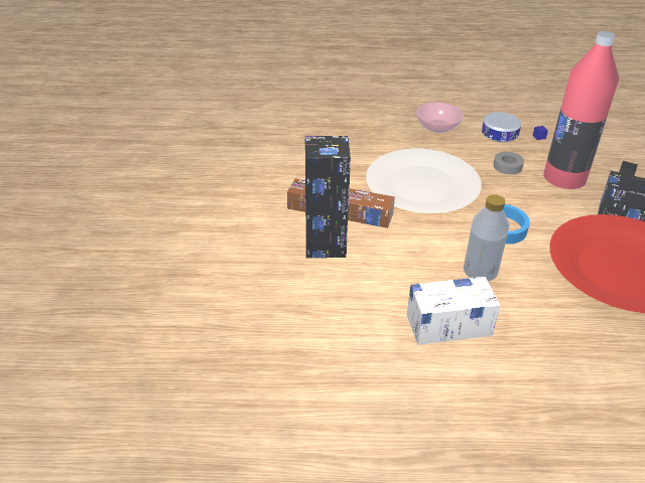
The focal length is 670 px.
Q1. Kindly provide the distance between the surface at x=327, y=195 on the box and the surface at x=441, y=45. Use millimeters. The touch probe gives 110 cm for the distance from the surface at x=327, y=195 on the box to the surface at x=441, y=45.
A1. 1100 mm

